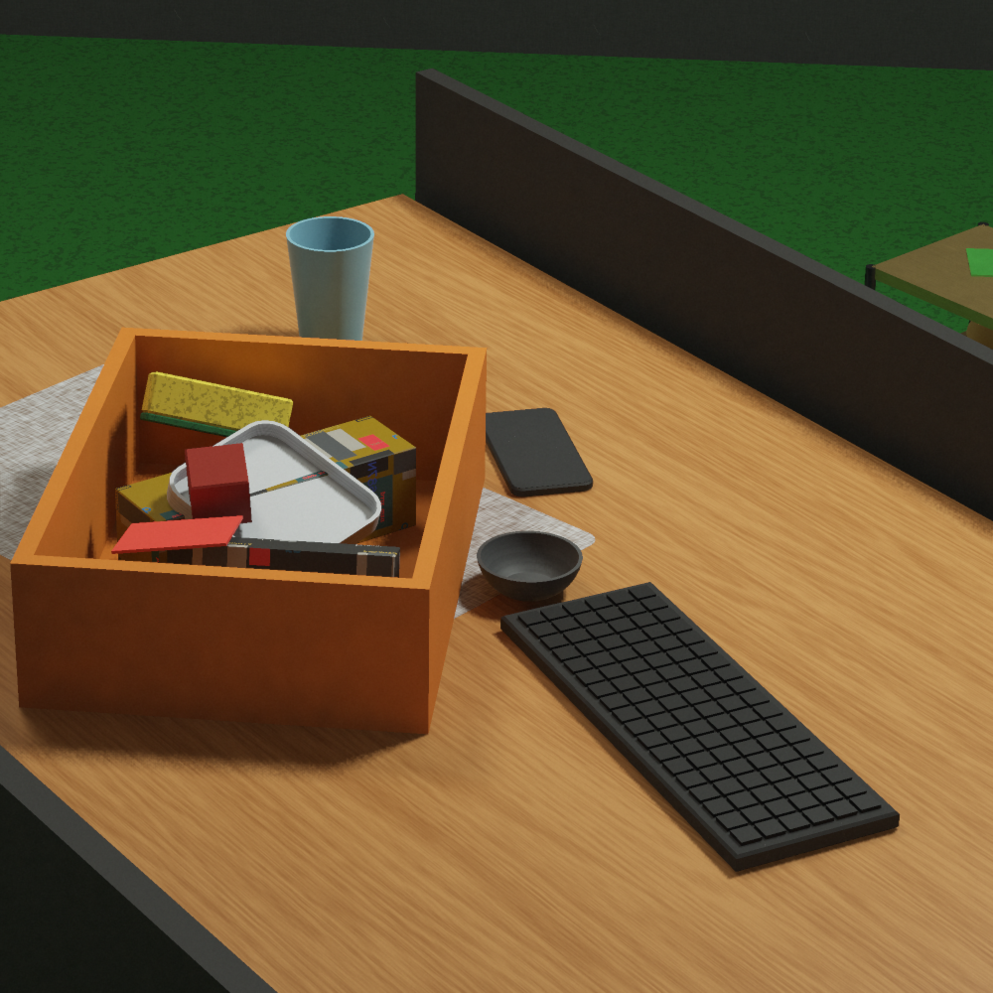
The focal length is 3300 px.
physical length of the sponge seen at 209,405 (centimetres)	11
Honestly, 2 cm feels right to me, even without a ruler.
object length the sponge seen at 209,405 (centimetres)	11
